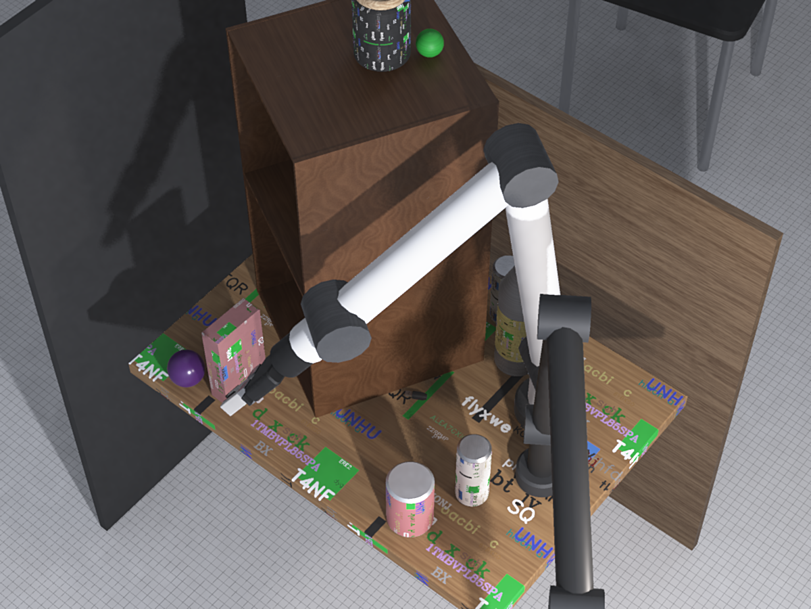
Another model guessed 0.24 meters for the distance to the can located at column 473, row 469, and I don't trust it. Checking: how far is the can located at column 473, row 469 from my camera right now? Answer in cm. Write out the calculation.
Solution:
True size ≈ 5.2 cm
Edges: (456, 469), (490, 471)
Size in the image = √((490 - 456)² + (471 - 469)²) = 34 px
Focal length ≈ 1620 px
Depth = focal length × true size / size in the image = 1620 × 5.2 / 34 = 247.8 cm
